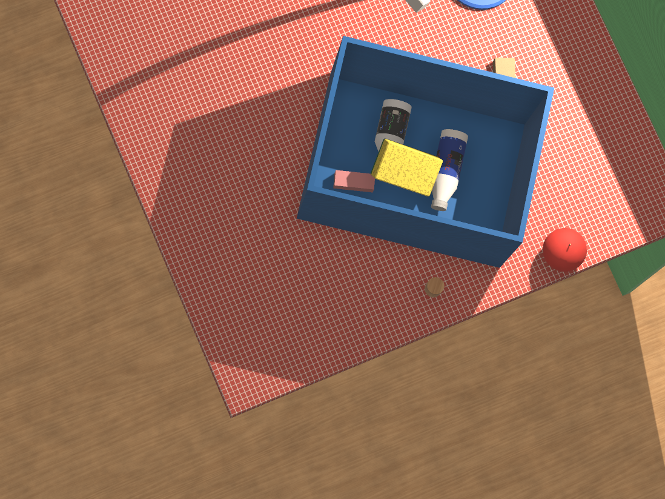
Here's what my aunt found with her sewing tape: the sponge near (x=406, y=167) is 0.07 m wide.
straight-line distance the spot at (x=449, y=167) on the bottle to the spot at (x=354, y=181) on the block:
0.16 m.
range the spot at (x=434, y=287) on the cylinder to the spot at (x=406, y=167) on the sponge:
0.21 m.
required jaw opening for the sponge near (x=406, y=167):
0.07 m.
